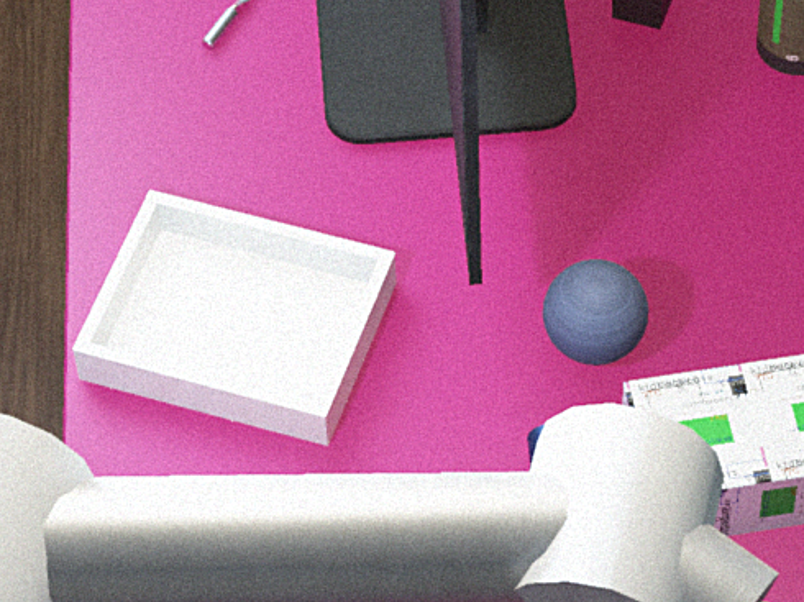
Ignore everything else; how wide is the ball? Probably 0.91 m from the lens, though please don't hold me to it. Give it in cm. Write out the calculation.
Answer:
Depth ≈ 194.7 cm
Opposite edges: (543, 312), (647, 312)
Apparent size = 647 − 543 = 104 px
Focal length ≈ 3140 px
Physical size = depth × apparent size / focal length = 194.7 × 104 / 3140 = 6.4 cm
